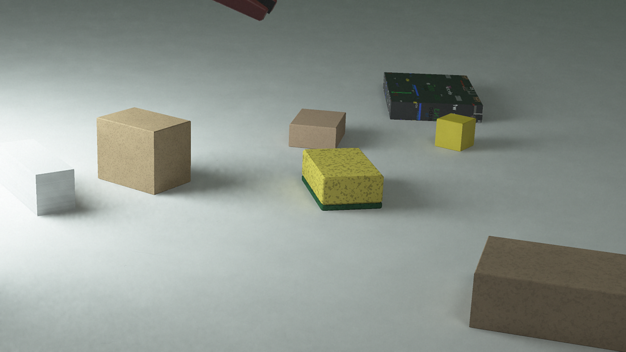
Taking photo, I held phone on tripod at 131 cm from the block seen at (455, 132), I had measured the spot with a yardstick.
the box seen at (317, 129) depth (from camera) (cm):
129.2
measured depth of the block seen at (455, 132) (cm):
131
